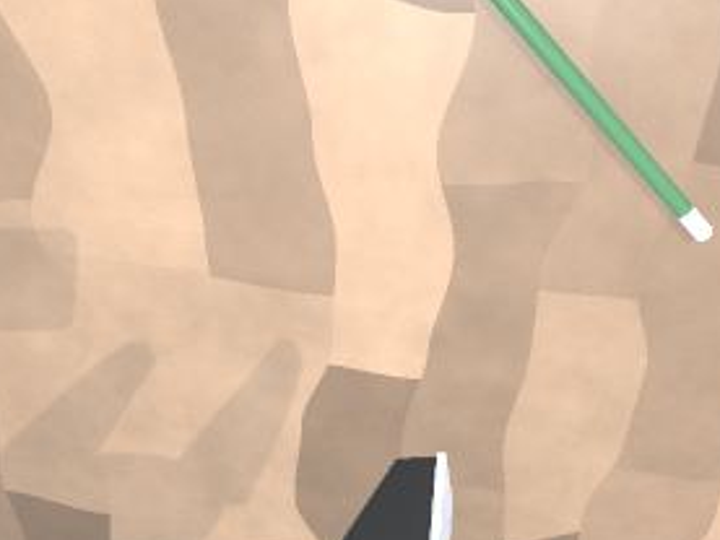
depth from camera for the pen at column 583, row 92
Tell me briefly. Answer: Roughly 11.3 in from the viewpoint.
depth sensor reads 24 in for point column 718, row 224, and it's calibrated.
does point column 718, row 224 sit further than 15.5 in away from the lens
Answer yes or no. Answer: yes
